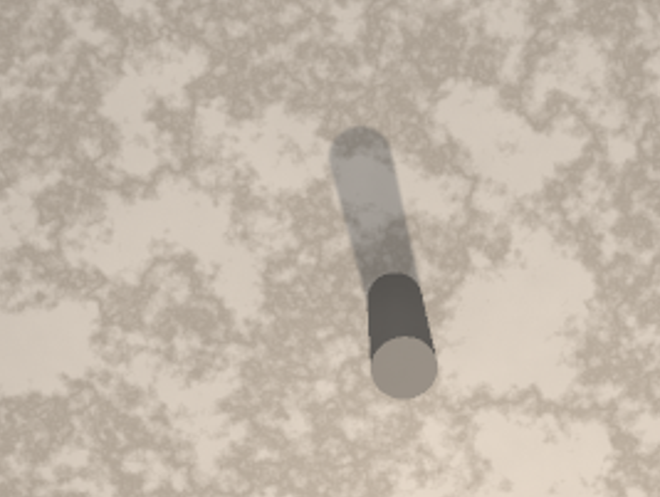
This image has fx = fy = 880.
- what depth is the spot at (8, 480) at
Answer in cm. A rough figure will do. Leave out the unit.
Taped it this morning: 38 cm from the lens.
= 38
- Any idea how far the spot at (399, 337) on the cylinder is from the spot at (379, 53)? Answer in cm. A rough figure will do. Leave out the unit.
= 11
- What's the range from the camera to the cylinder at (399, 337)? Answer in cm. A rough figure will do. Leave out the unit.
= 29
